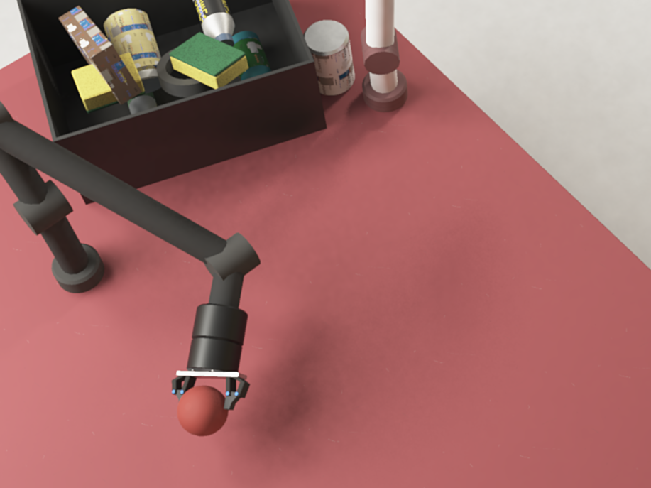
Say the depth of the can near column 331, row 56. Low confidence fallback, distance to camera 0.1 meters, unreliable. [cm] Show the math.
Actual size ≈ 6.0 cm
Edge pixels: (315, 61), (351, 51)
Apparent size = √((351 − 315)² + (61 − 51)²) = 37 px
Focal length ≈ 1230 px
Distance from the camera = focal length × actual size ÷ apparent size = 1230 × 6.0 ÷ 37 = 199.5 cm
